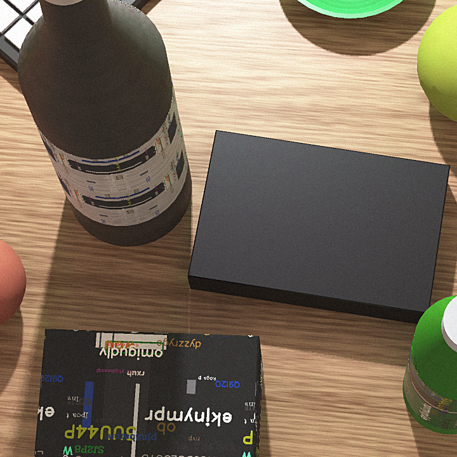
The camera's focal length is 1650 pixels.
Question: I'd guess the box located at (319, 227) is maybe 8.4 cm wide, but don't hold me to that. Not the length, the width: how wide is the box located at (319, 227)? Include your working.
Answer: Depth ≈ 98.3 cm
Edge pixels: (306, 307), (330, 147)
Size in the image = sqrt((330 - 306)^2 + (307 - 147)^2) = 162 px
Actual size = depth * size in the image / focal length = 98.3 * 162 / 1650 = 9.7 cm
